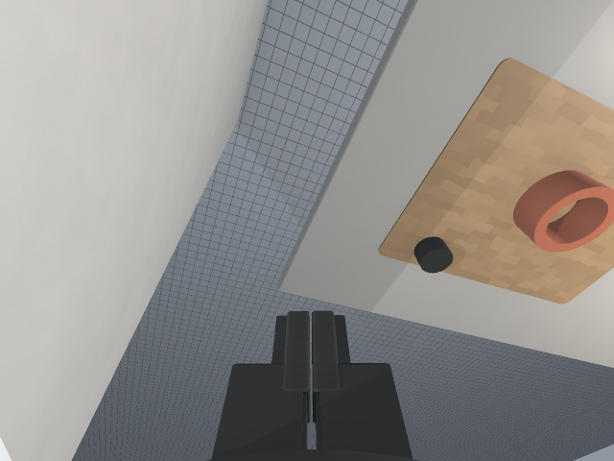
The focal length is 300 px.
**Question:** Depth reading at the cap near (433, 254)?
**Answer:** 445 millimetres

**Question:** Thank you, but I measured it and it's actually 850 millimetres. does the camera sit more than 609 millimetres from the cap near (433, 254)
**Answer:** Yes

